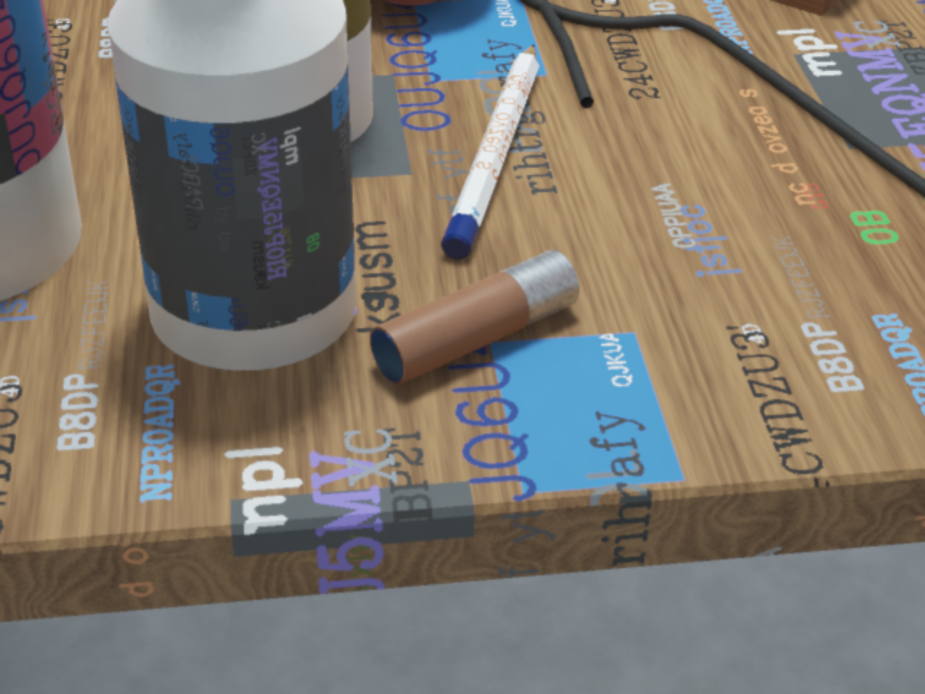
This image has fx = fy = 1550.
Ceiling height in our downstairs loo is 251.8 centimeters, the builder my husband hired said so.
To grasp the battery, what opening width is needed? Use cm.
1.7 centimeters

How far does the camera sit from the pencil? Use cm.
52.7 centimeters

